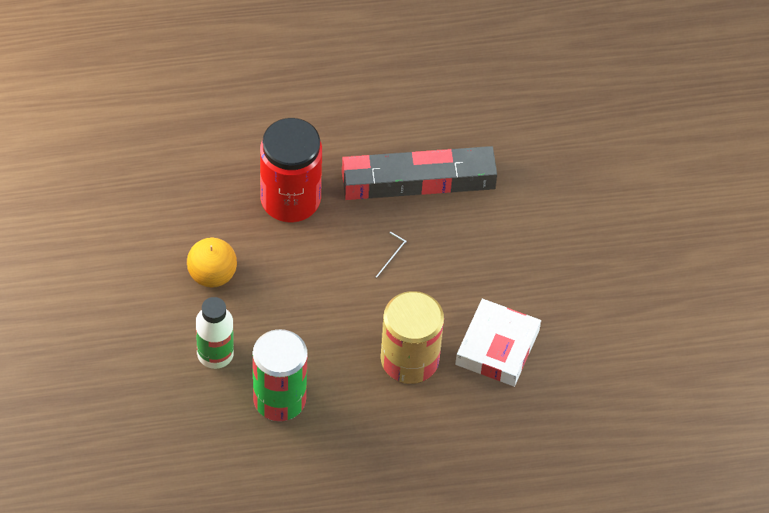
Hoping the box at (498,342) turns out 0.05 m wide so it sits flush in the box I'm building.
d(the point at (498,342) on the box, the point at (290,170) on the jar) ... 0.34 m.
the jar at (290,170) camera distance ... 3.36 m.
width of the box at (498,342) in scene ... 0.08 m.
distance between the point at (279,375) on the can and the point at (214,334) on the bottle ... 0.12 m.
